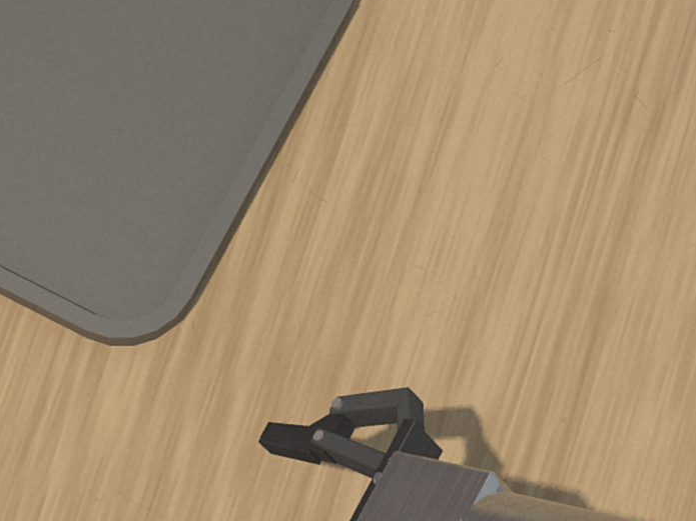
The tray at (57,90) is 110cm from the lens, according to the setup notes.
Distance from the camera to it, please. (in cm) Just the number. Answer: 110
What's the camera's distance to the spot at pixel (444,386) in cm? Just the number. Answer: 107.5
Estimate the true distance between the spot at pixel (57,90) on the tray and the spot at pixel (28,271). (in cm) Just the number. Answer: 8.1
